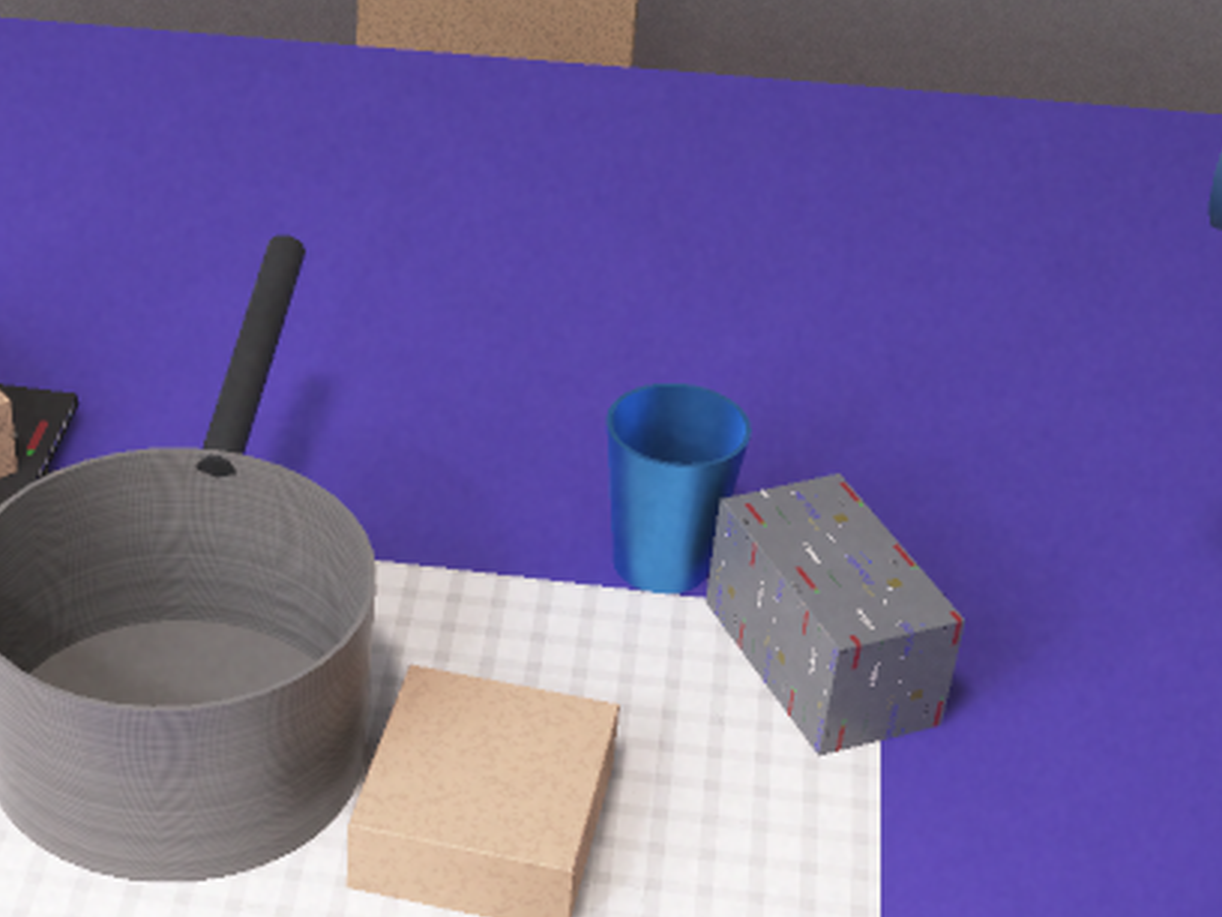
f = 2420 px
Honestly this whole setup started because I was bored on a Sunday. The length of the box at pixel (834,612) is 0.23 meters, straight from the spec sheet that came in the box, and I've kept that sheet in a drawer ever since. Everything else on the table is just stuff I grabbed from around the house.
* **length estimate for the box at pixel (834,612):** 0.23 meters
